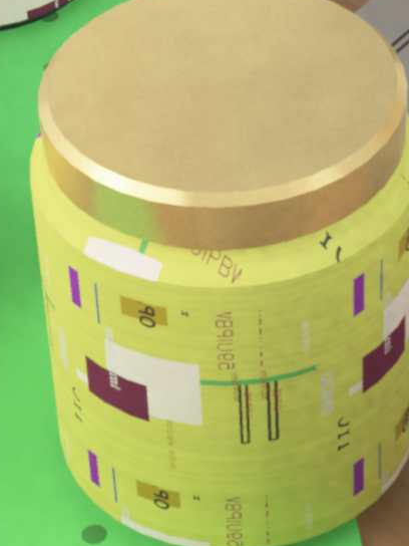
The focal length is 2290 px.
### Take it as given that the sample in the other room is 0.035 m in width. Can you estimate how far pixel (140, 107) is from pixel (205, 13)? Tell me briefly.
roughly 0.035 m

